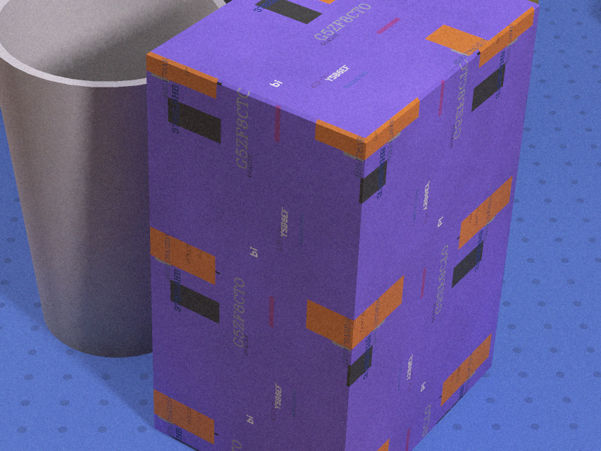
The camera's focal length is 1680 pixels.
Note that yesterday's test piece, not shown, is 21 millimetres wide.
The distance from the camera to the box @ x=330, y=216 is 417 millimetres.
